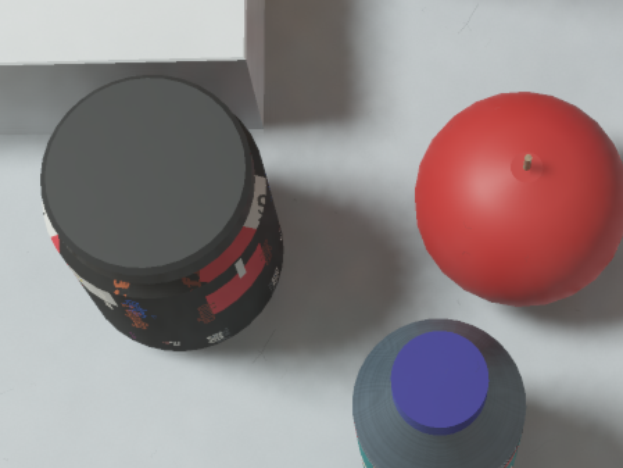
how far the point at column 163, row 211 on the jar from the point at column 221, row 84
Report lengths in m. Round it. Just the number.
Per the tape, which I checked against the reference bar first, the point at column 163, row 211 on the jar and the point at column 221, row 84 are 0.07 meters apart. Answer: 0.07
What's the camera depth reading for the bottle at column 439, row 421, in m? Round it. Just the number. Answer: 0.44
